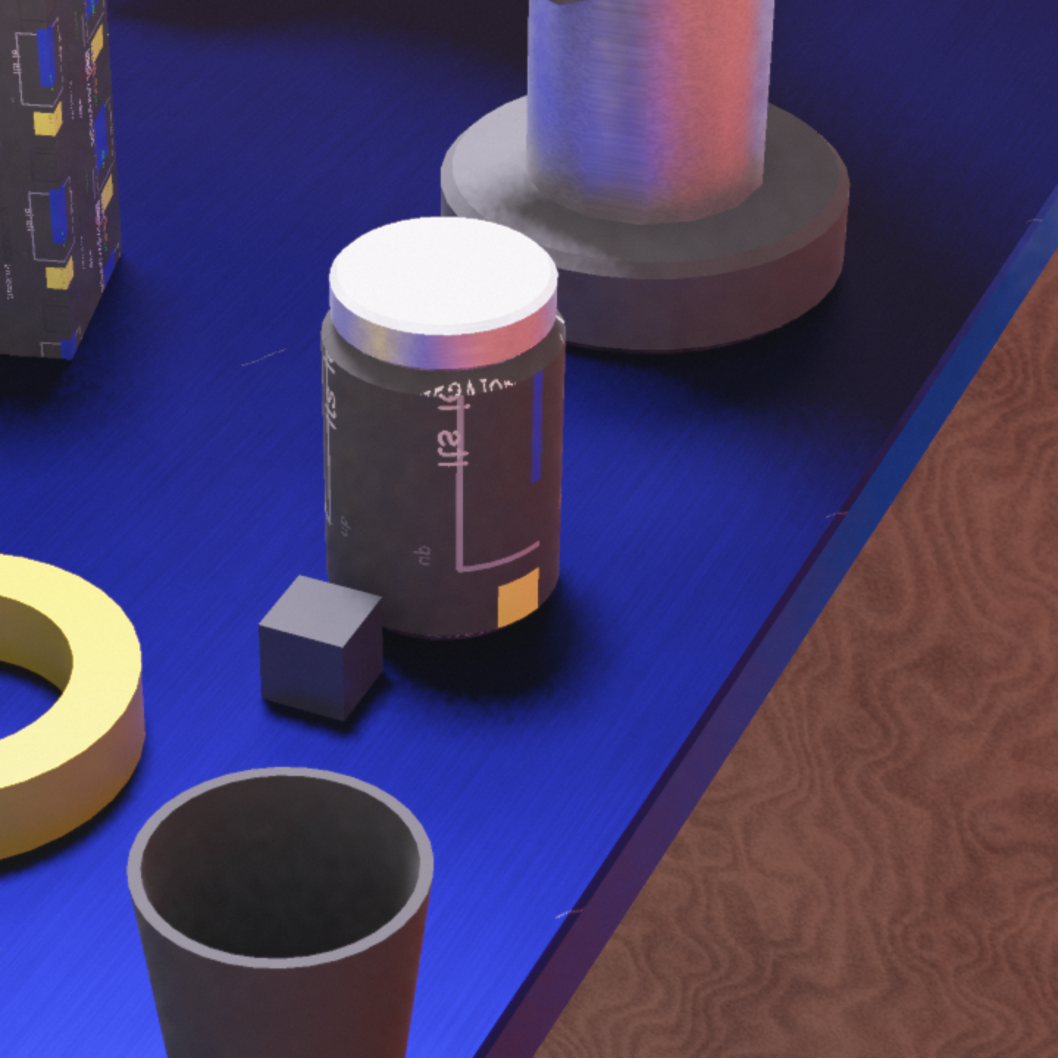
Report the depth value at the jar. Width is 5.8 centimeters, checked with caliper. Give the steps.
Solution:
True span = 5.8 cm, as given
Opposite edges: (324, 429), (562, 429)
Span in the image = 562 - 324 = 238 px
Focal length ~ 3190 px
Distance = focal length * true span / span in the image = 3190 * 5.8 / 238 = 77.7 cm
